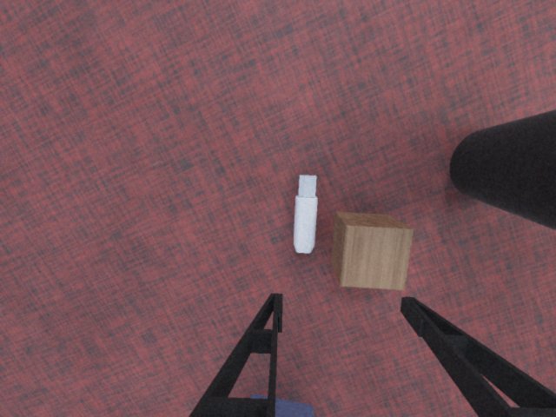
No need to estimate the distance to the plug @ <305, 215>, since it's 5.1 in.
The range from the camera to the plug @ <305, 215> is 5.1 in.
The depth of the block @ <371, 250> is 4.4 in.
